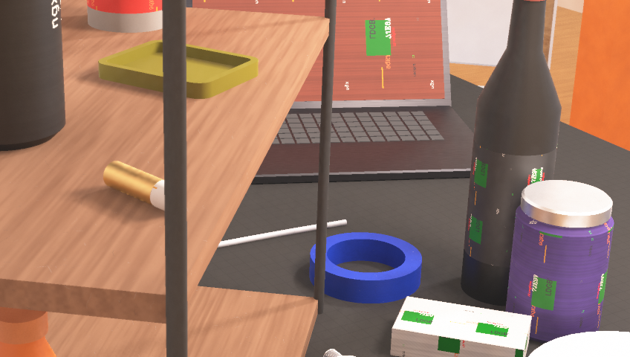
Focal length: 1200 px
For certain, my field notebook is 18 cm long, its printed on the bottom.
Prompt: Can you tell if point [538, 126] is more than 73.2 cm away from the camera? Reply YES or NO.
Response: YES

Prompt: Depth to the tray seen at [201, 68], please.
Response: 83.5 cm or so.

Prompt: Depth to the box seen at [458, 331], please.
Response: 101.6 cm from the camera.

